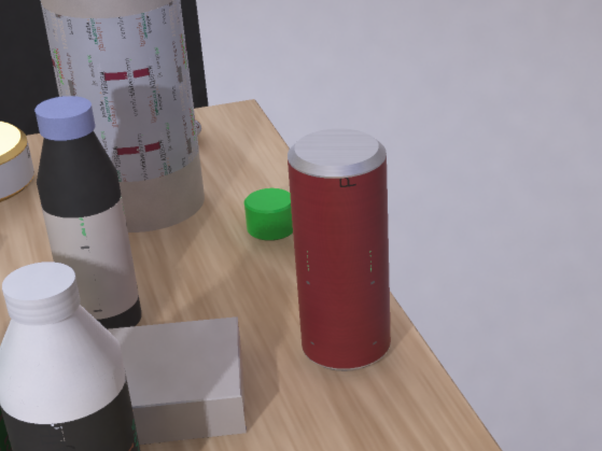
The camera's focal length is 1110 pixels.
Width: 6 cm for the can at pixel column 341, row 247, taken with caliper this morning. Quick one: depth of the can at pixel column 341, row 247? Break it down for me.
True size = 6.0 cm (from the question)
Edge pixels: (294, 251), (388, 247)
Apparent size = sqrt((388 - 294)^2 + (251 - 247)^2) = 94 px
Distance from the camera = focal length * true size / apparent size = 1110 * 6.0 / 94 = 70.9 cm
